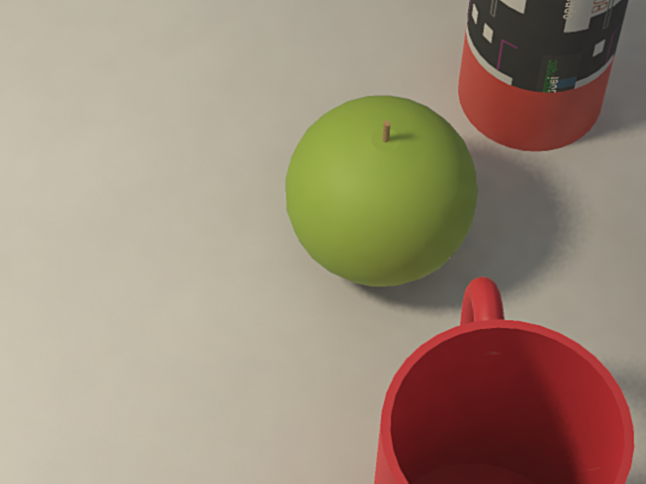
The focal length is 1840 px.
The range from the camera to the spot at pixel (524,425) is 0.635 metres.
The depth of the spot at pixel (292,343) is 0.698 metres.
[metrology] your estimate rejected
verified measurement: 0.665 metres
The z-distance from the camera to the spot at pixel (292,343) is 0.665 metres.
